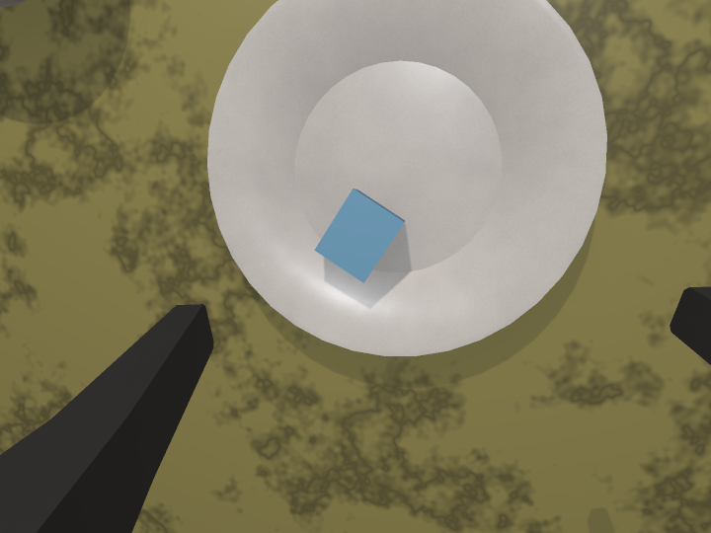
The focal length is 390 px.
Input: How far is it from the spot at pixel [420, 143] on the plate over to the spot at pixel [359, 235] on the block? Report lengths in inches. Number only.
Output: 2
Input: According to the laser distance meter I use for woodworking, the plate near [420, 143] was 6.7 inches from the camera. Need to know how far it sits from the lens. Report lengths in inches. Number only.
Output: 6.7
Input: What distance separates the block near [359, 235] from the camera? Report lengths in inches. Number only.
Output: 6.4
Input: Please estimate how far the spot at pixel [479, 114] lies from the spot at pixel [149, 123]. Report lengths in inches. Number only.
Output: 6.1
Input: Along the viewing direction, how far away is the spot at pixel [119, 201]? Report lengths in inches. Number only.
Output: 7.8
